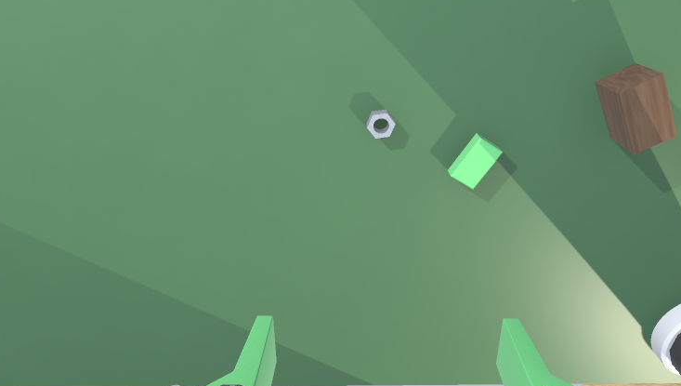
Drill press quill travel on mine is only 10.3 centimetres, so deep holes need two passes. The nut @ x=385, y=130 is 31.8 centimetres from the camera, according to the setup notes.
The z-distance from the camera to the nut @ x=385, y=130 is 31.8 centimetres.
